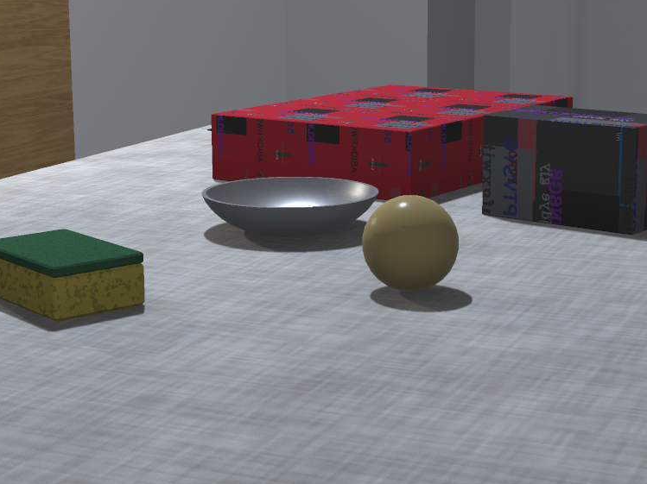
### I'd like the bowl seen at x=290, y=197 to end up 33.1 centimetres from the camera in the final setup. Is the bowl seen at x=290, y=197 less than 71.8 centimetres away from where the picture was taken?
no

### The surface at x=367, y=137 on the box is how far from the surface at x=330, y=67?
290.3 centimetres

